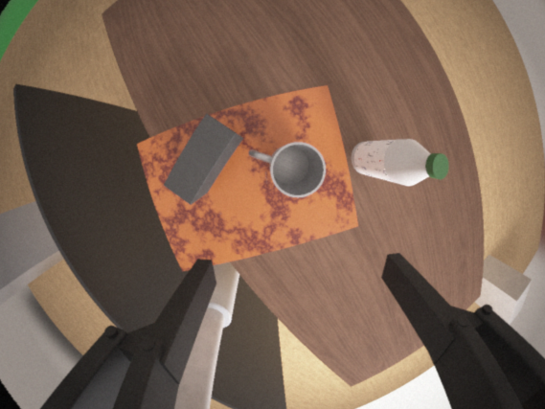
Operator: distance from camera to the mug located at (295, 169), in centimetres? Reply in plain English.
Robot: Depth: 37.3 cm.
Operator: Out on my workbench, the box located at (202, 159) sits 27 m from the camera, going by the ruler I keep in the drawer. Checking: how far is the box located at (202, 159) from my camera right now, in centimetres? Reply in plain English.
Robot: Roughly 27.3 cm. The 27 m figure must have the wrong number or unit.
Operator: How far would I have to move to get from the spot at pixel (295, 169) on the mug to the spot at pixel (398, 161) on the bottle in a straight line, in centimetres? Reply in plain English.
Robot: Straight line: 18.8 cm.
